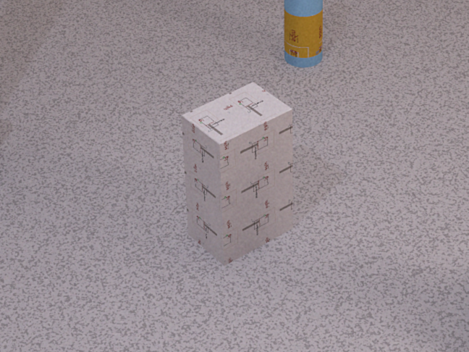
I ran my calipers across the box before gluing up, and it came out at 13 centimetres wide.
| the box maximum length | 20 centimetres |
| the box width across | 13 centimetres |
